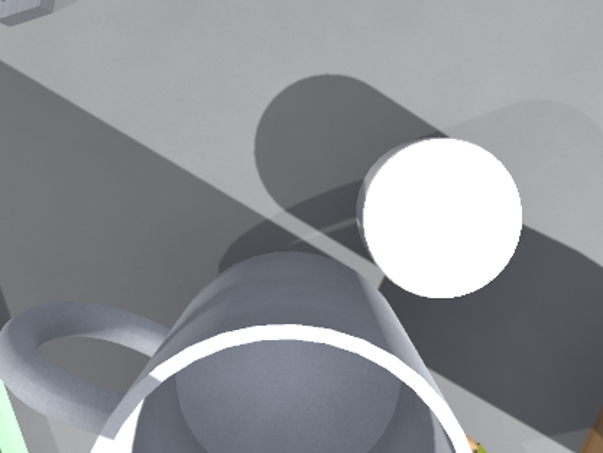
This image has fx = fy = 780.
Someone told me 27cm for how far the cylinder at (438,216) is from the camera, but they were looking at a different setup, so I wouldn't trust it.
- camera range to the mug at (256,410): 26.8cm
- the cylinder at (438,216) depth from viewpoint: 24.2cm
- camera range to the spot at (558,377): 27.2cm
